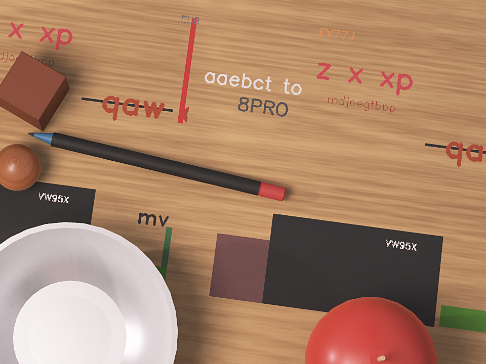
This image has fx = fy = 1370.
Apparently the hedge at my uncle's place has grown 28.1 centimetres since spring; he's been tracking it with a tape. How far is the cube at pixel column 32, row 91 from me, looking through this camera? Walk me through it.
True span ≈ 3.4 cm
Edges: (6, 75), (57, 106)
Span in the image = √((57 − 6)² + (106 − 75)²) = 60 px
Distance = focal length × true span / span in the image = 1370 × 3.4 / 60 = 77.6 cm
